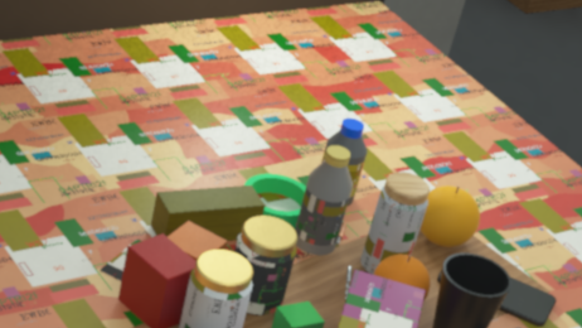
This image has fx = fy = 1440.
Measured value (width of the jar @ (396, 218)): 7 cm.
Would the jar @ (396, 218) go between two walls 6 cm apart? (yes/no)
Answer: No
